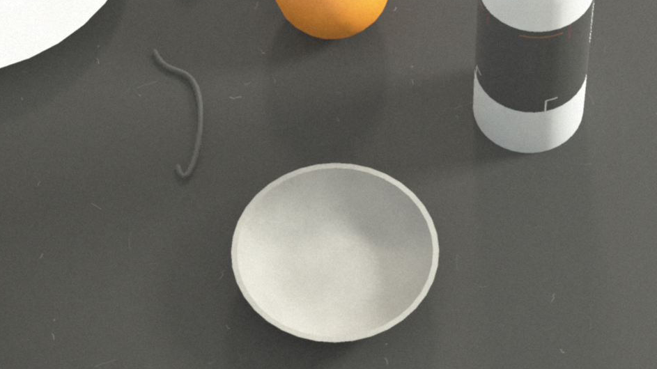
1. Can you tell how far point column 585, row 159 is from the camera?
5.2 ft
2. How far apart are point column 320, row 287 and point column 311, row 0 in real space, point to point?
0.5 ft
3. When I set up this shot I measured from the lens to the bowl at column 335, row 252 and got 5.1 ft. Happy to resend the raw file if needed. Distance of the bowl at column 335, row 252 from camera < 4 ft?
no
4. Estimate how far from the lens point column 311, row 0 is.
5.2 ft
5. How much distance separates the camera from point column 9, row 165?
5.2 ft
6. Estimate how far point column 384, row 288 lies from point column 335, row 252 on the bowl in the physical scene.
0.1 ft
